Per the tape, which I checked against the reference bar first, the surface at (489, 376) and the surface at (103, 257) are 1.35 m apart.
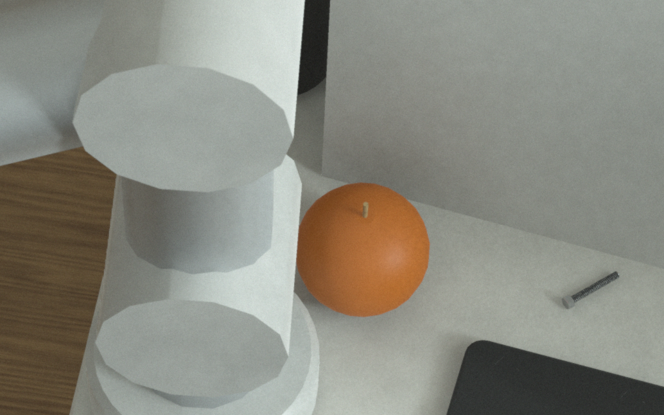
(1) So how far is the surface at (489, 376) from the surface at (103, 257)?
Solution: 1.35 m
